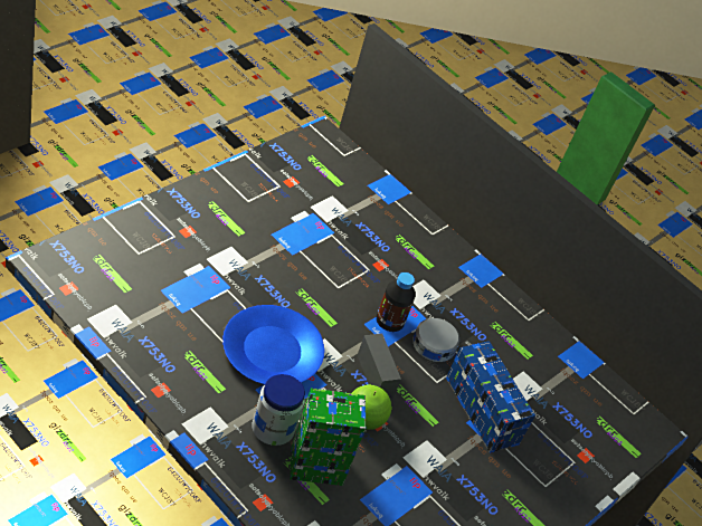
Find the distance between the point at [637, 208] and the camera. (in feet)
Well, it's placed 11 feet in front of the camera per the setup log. 11 feet
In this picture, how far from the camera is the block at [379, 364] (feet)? 6 feet
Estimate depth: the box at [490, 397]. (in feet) 6 feet
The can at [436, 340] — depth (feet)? 6 feet
